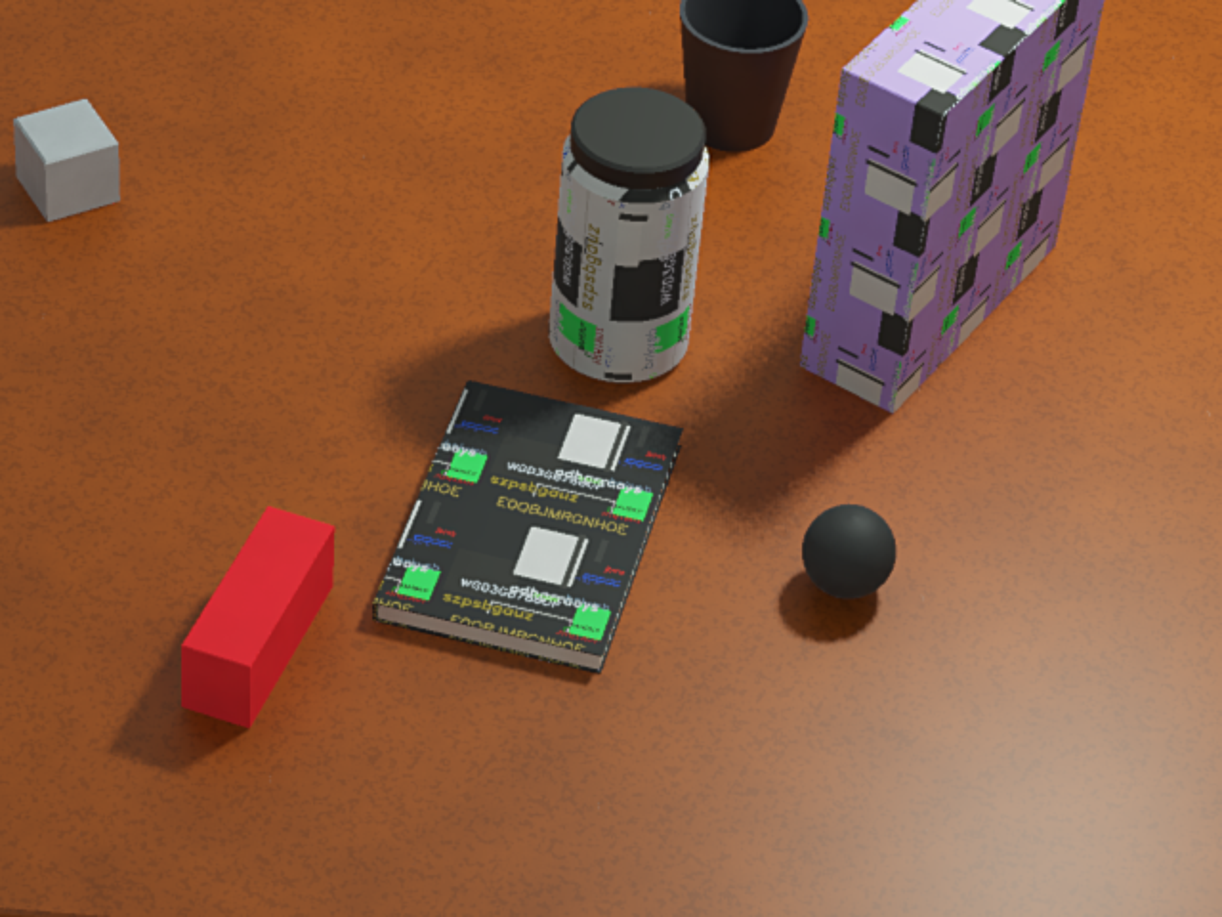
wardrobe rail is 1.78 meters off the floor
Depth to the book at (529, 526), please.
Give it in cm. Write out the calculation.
True size ≈ 12.1 cm
Endpoints: (422, 487), (638, 563)
Size in the image = √((638 − 422)² + (563 − 487)²) = 229 px
Focal length ≈ 3800 px
Depth = focal length × true size ÷ size in the image = 3800 × 12.1 ÷ 229 = 200.8 cm
